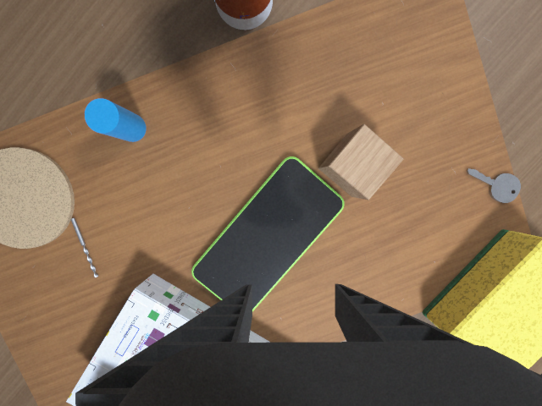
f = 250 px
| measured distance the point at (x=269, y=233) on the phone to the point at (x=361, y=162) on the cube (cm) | 10 |
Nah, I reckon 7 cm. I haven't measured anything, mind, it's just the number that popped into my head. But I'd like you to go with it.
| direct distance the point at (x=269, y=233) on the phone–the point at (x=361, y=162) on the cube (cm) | 10 |
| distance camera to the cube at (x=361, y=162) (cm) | 19 |
